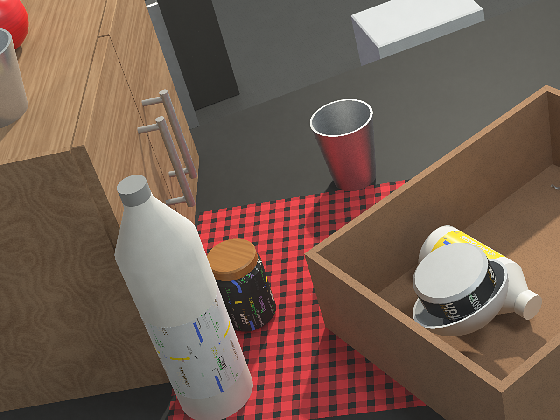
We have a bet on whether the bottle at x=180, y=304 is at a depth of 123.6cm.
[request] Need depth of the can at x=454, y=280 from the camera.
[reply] Roughly 106.7cm.
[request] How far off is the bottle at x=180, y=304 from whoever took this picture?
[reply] Around 103cm.
